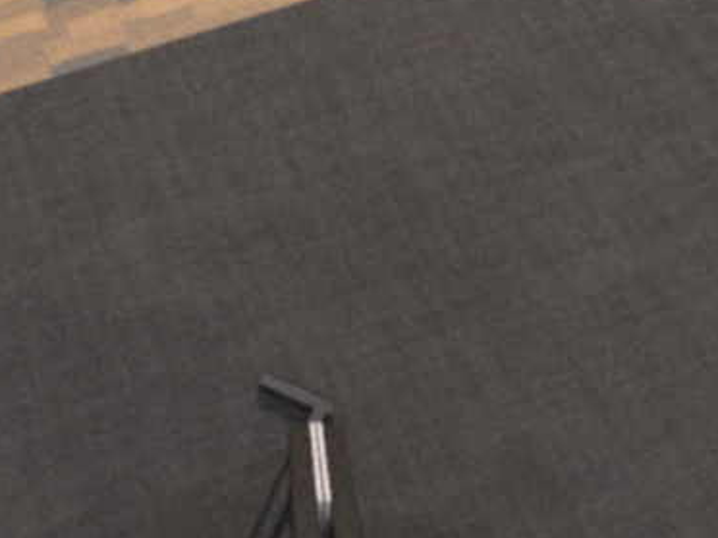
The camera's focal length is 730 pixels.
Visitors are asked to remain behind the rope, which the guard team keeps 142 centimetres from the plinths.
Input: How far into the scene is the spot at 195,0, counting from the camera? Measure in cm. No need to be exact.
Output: The spot at 195,0 sits about 129 centimetres away.
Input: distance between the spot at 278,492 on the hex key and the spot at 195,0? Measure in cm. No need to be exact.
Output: It's about 123 centimetres.
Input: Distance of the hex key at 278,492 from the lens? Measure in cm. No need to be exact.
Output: I'd estimate 22 centimetres.
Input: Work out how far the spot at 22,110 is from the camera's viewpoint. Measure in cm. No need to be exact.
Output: About 27 centimetres.
